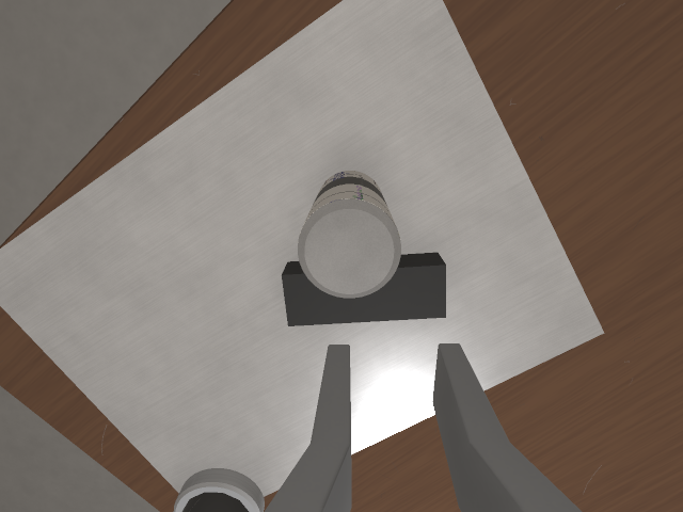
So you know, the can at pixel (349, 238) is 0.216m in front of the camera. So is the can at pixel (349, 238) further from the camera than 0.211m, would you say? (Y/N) Y
